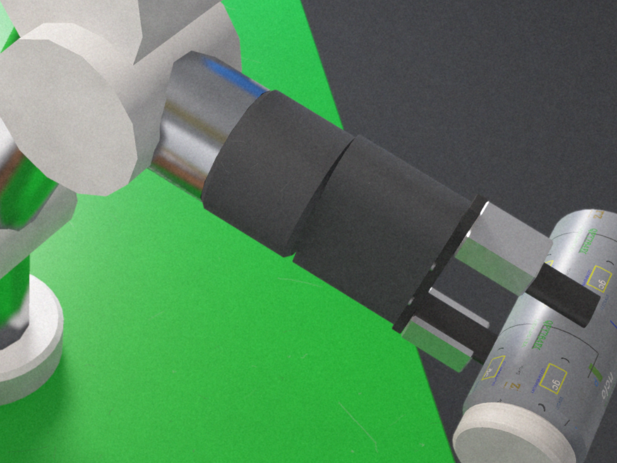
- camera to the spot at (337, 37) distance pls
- around 246.2 cm
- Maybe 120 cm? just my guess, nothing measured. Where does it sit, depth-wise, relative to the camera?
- around 246.2 cm
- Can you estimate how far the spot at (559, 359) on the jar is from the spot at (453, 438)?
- around 6.2 cm
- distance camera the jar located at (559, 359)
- around 52.8 cm
